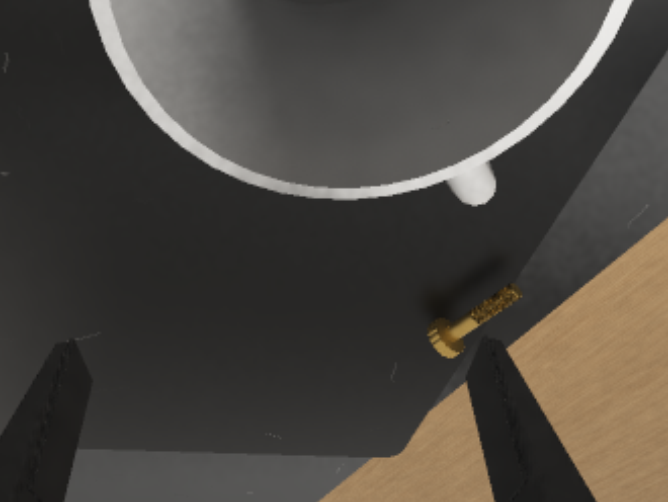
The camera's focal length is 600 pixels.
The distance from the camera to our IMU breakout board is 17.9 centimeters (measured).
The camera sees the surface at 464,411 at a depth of 232.3 centimeters.
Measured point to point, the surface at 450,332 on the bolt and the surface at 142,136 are 17.1 centimeters apart.
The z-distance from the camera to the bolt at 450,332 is 29.6 centimeters.
